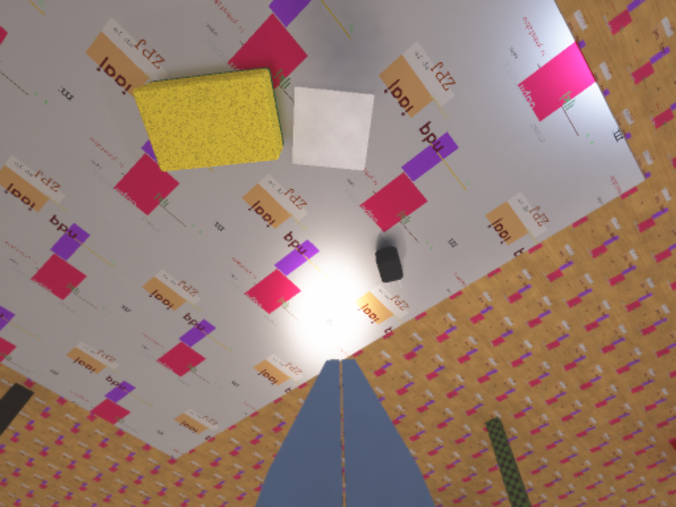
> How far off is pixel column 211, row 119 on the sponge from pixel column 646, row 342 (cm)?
Straight line: 192.2 cm.
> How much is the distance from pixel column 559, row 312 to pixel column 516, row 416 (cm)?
I'd say 63.6 cm.
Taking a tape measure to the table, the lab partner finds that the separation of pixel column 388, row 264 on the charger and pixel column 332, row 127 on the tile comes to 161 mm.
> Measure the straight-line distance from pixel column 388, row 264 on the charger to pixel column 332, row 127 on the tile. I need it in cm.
I'll go with the given 16.1 cm.
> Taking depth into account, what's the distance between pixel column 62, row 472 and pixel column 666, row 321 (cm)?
316.2 cm
